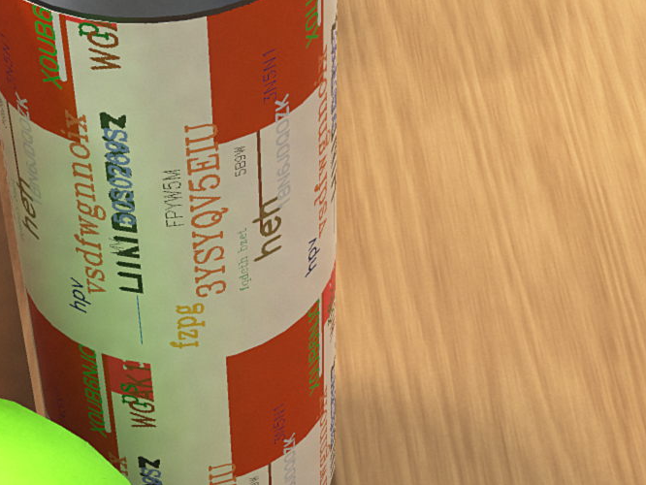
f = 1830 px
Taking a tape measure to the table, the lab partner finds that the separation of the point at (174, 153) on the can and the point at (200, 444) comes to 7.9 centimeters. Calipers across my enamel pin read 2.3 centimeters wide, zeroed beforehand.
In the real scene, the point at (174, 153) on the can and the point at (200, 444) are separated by 7.9 centimeters, point to point.
